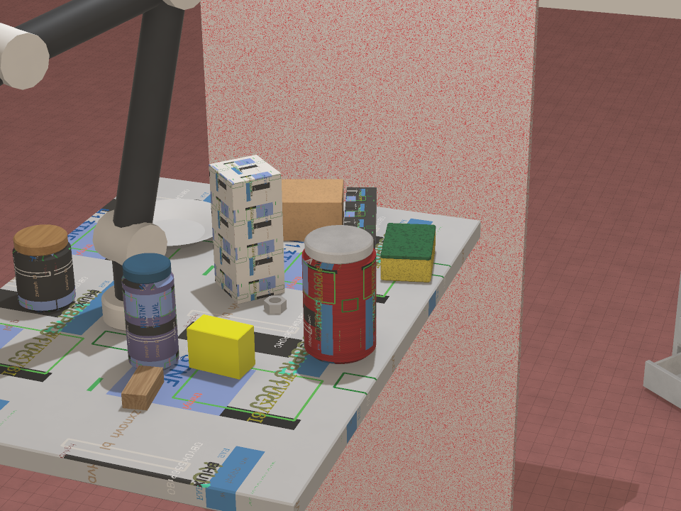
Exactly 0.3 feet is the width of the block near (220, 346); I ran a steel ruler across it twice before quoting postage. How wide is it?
0.3 feet
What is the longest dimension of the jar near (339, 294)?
0.6 feet
